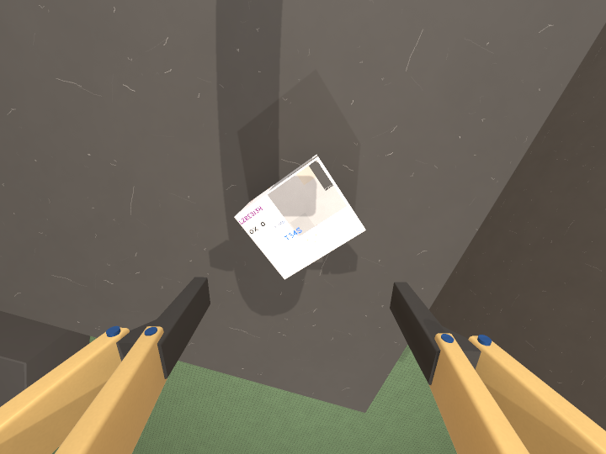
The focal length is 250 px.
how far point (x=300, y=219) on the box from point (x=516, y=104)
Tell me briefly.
Straight-line distance, point (x=300, y=219) on the box to point (x=516, y=104): 29 cm.
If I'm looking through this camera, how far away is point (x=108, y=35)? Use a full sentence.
Seen from the camera, point (x=108, y=35) lies at a depth of 28.3 cm.
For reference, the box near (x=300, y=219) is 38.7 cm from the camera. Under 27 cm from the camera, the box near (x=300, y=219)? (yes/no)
No
